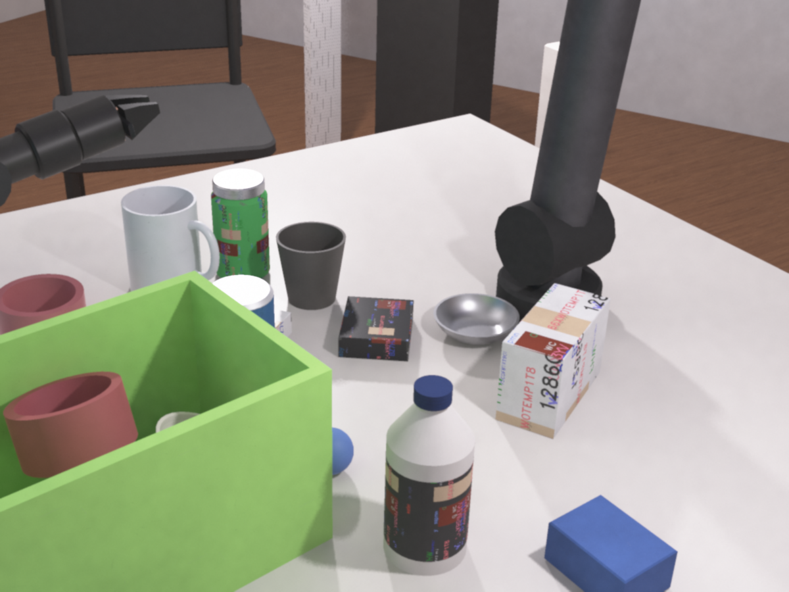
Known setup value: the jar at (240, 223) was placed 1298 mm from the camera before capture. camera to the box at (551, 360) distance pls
1041 mm
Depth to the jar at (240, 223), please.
1298 mm
